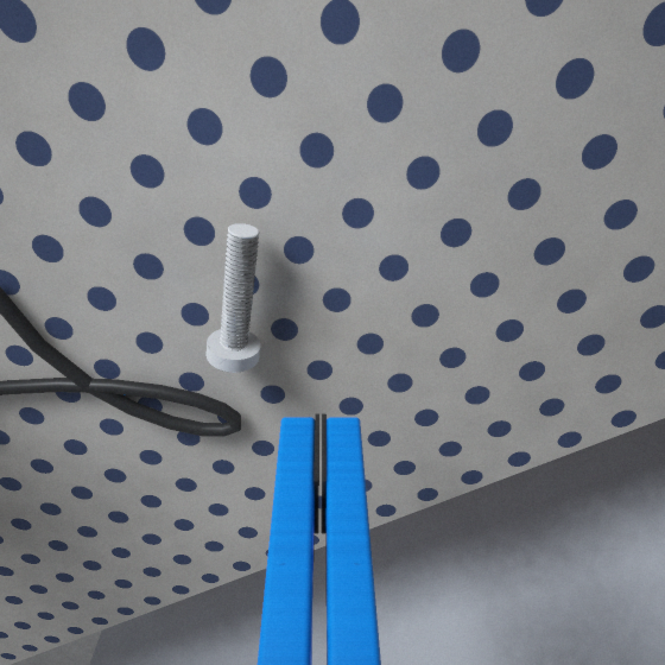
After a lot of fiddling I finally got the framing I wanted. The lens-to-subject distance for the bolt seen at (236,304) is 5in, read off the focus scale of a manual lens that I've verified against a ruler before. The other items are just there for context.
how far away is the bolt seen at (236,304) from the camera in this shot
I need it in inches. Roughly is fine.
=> 5
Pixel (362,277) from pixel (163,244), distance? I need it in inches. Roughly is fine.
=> 2
